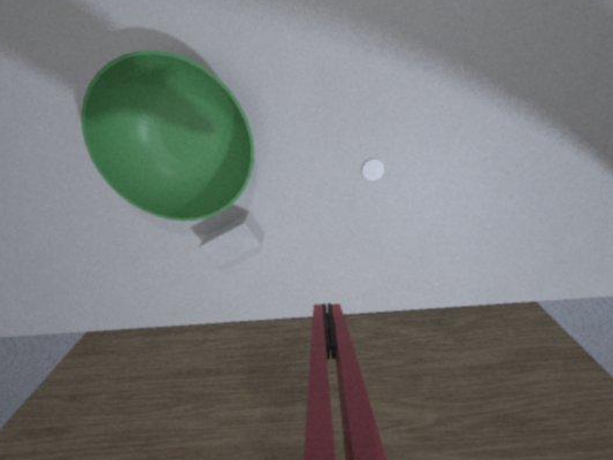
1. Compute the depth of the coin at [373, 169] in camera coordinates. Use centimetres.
Close to 31.8 cm.
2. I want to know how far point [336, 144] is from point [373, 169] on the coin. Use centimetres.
Straight line: 5 cm.
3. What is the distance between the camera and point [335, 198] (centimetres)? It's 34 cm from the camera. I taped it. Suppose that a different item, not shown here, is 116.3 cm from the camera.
Depth: 34 cm.
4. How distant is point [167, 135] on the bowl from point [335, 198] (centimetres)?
I get 19.4 cm.
